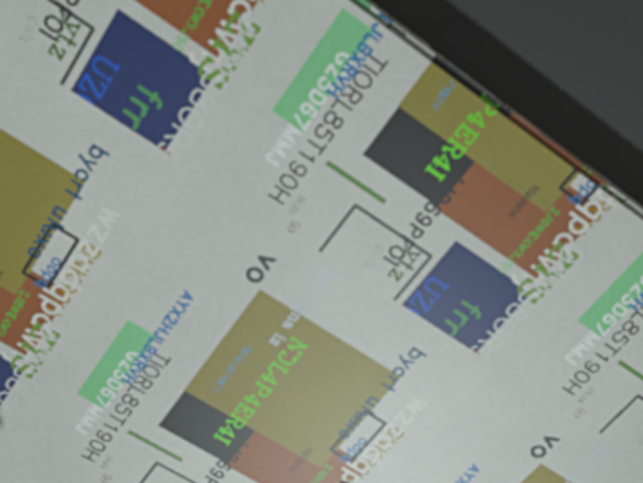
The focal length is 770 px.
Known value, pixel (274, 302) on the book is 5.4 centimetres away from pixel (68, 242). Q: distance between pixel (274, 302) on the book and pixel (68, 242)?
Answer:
According to the information above, 5.4 centimetres.
